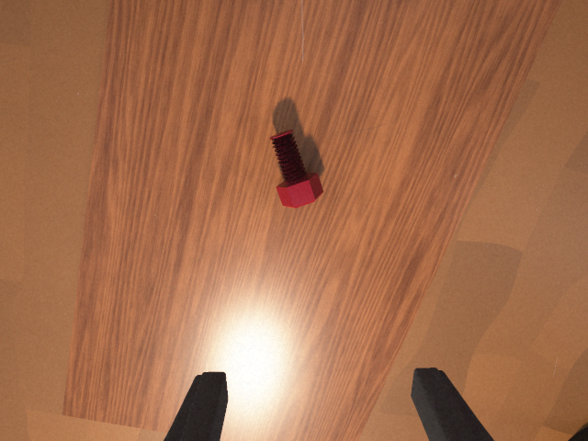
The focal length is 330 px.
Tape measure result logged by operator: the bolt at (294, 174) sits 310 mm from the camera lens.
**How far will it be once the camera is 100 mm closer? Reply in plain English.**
Going by the figure you gave, it's 210 mm.

